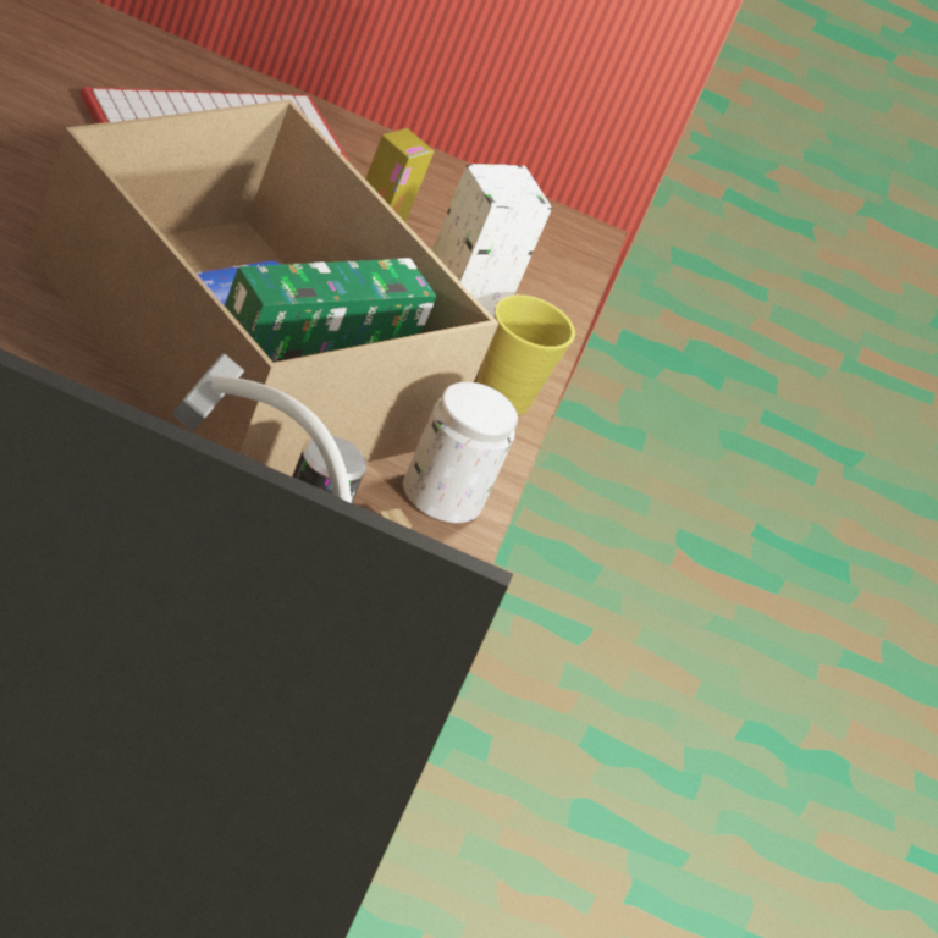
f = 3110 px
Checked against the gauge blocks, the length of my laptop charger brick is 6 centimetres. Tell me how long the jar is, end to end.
~15 centimetres.
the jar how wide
~9 centimetres.
